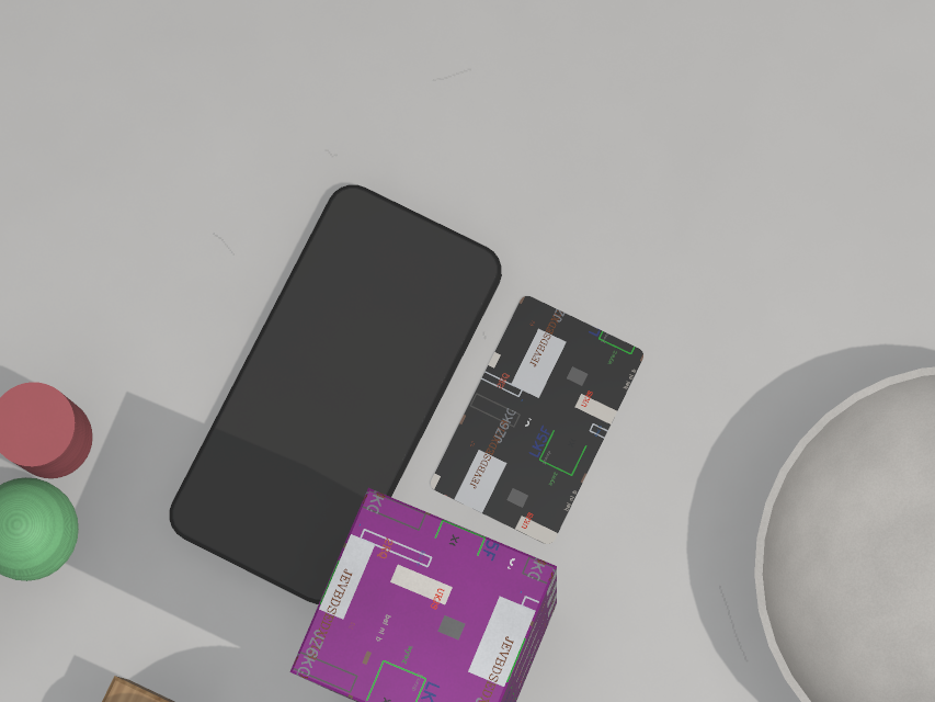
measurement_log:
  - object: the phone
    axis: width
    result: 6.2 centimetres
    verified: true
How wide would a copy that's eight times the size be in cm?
Going by the figure you gave, it's 49.6 centimetres.
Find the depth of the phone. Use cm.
The camera sees the phone at a depth of 92 centimetres.
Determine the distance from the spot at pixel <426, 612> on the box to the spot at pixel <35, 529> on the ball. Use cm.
Measured point to point, the spot at pixel <426, 612> on the box and the spot at pixel <35, 529> on the ball are 18.1 centimetres apart.
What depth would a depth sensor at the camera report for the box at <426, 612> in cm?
The distance from the camera to the box at <426, 612> is 76.1 centimetres.
